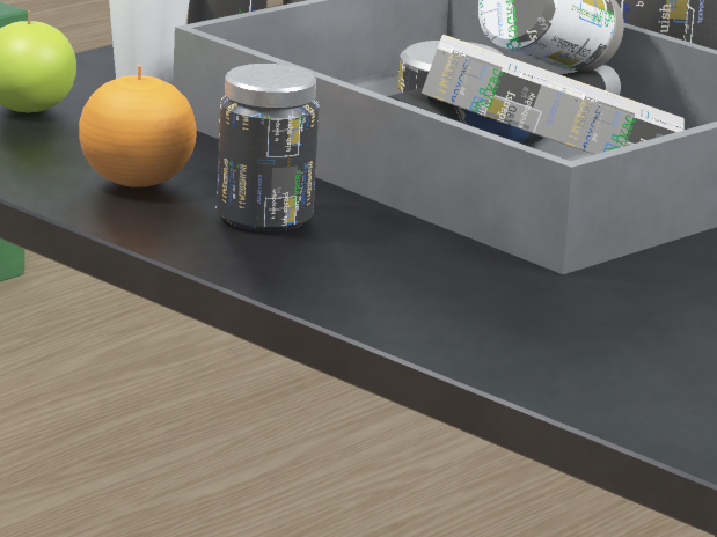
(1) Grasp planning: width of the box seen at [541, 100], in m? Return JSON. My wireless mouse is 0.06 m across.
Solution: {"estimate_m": 0.05}
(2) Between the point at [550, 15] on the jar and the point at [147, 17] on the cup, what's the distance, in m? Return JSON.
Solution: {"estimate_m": 0.32}
